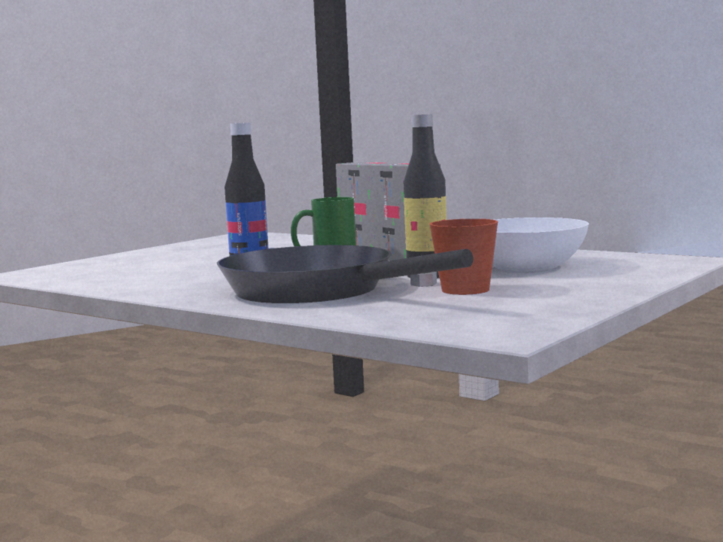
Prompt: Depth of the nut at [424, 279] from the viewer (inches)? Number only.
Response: 50.4

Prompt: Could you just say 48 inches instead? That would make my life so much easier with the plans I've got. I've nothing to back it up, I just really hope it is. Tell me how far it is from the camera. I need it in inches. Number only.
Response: 50.4

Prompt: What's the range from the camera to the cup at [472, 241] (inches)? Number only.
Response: 46.8

